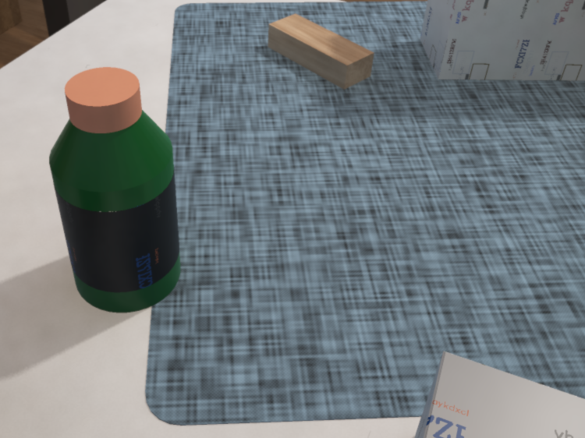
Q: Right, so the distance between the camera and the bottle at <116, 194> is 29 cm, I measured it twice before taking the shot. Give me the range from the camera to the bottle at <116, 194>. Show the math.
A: Distance ≈ 29.0 cm (your figure)
No estimate is needed, so the answer is 29.0 cm.
